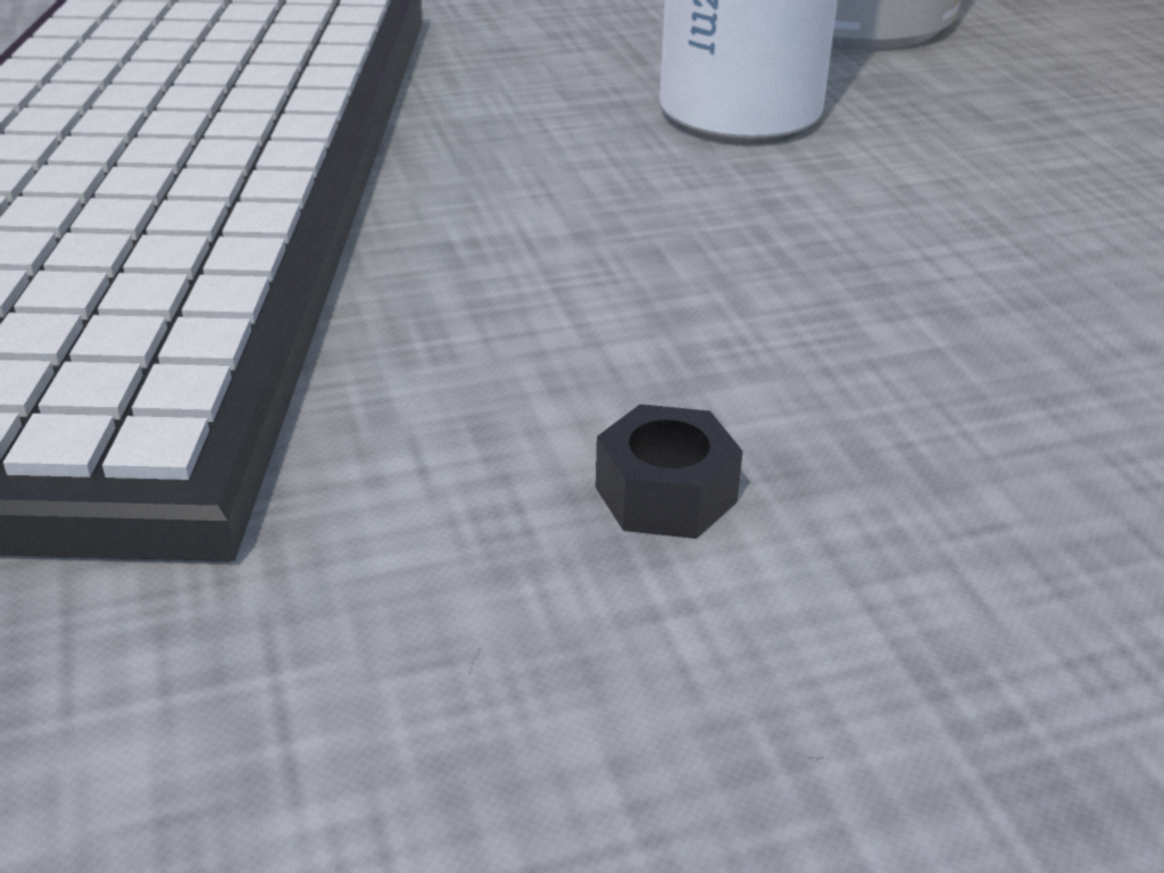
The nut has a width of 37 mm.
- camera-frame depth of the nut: 327 mm
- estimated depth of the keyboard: 405 mm
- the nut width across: 37 mm
